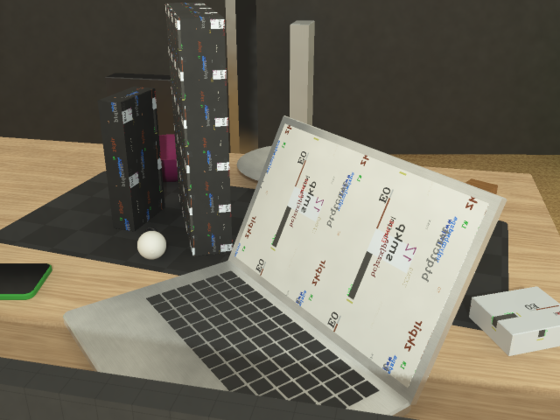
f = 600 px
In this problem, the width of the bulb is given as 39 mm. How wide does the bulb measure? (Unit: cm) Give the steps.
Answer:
Real size = 3.9 cm (your figure)
There's nothing to calculate: the width is 3.9 cm.
